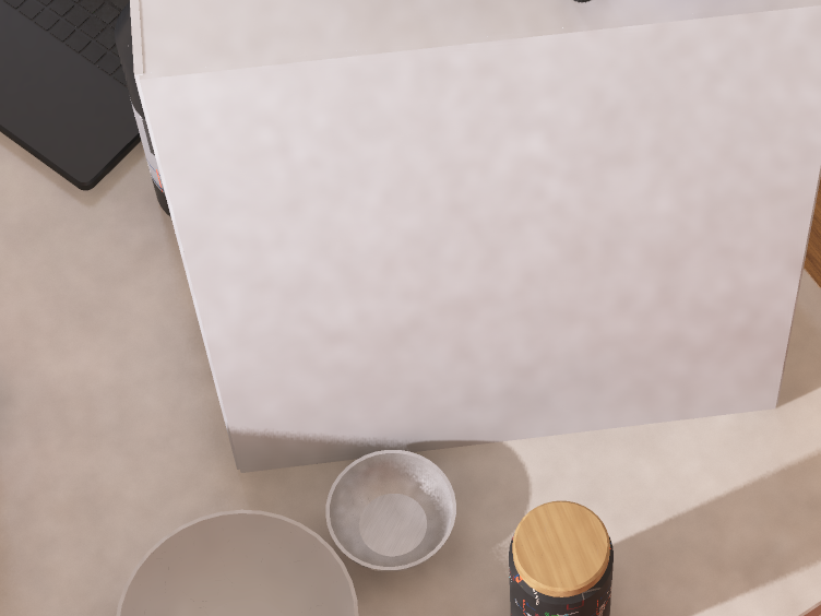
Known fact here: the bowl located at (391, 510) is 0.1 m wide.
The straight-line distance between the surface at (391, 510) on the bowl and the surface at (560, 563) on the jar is 0.23 m.
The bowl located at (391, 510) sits 1.99 m from the camera.
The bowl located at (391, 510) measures 0.1 m across.
